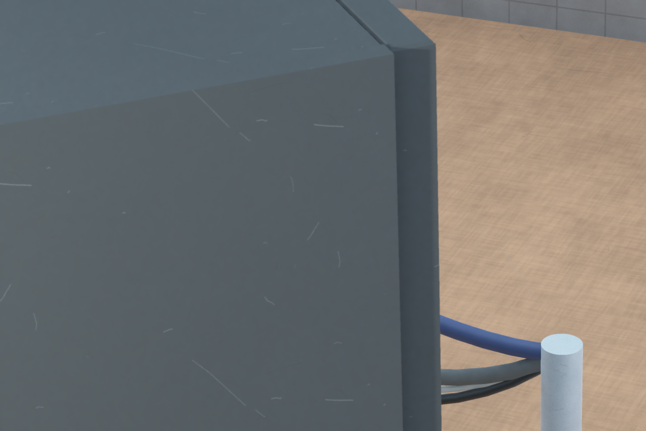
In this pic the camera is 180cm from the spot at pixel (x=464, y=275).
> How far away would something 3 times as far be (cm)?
It works out to 540cm.
